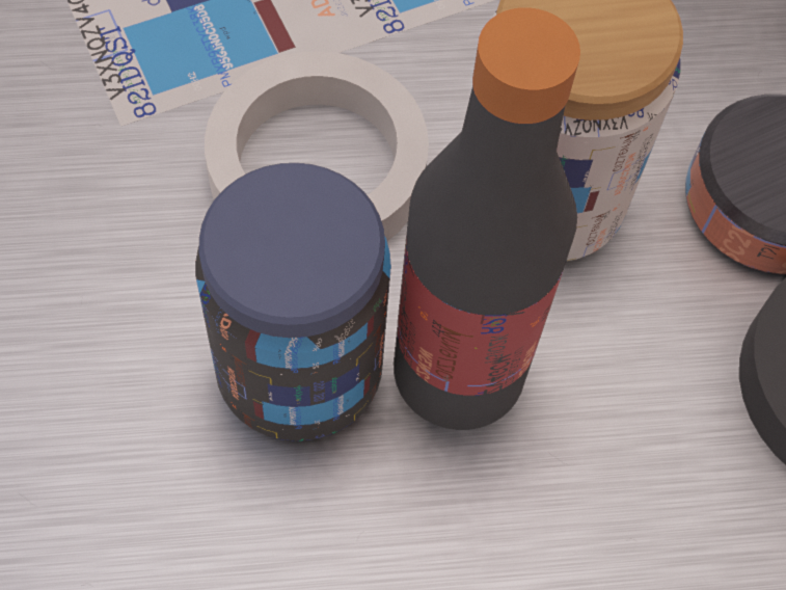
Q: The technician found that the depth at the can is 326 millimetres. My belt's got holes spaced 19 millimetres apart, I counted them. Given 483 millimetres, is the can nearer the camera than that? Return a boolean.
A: True
